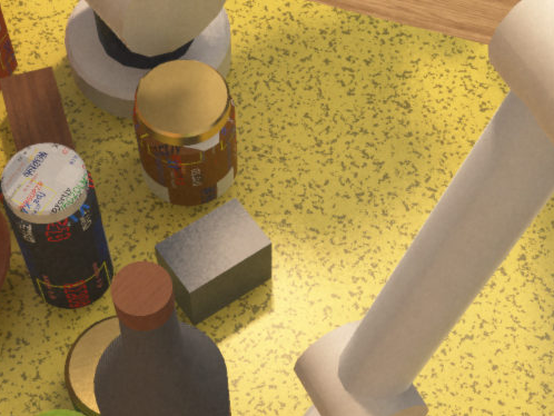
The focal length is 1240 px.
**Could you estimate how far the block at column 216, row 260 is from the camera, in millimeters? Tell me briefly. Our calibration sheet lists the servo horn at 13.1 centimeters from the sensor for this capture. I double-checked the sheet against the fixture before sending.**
892 mm, roughly.

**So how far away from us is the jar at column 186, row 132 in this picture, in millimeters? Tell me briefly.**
896 mm, roughly.

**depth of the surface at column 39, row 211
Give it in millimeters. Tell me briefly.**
Roughly 813 mm.

